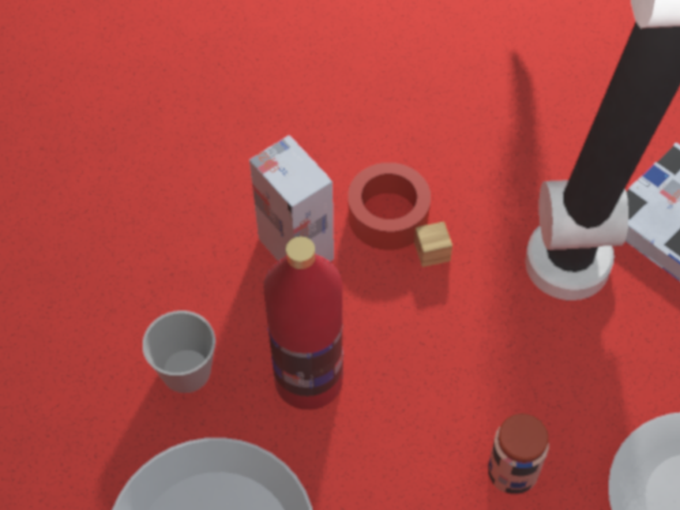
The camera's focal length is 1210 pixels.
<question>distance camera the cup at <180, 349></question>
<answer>Roughly 1.55 m.</answer>
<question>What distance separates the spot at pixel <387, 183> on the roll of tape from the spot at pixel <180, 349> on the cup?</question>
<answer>Roughly 0.37 m.</answer>
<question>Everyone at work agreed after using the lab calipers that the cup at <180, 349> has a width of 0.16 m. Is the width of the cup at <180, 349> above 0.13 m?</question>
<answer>Yes</answer>
